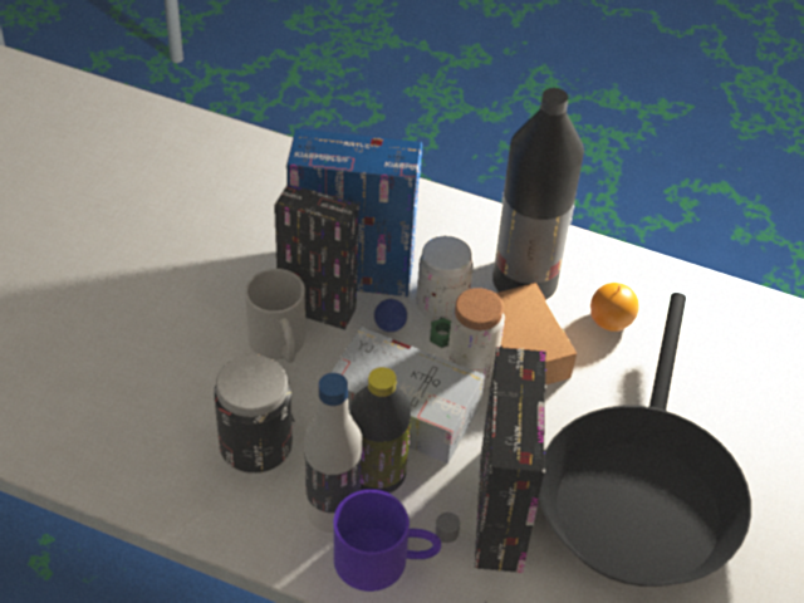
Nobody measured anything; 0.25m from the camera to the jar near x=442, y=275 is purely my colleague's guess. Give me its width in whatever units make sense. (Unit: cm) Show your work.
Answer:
Depth ≈ 167.0 cm
Edge pixels: (417, 275), (471, 280)
Size in pixels = √((471 - 417)² + (280 - 275)²) = 54 px
Focal length ≈ 1350 px
Physical size = depth · size in pixels / focal length = 167.0 · 54 / 1350 = 6.7 cm
